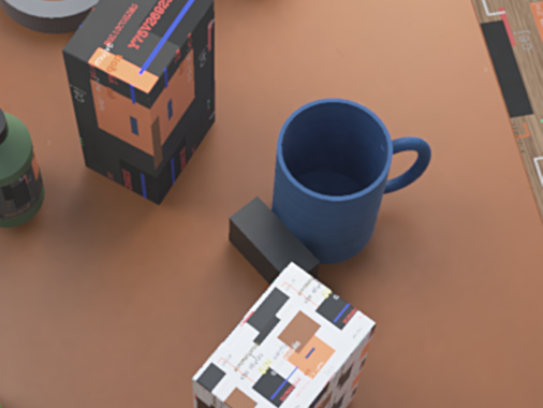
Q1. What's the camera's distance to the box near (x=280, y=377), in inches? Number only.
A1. 31.2

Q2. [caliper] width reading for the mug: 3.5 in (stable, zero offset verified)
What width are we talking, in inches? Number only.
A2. 3.5

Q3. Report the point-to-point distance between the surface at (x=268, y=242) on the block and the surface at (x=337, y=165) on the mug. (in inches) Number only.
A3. 3.8

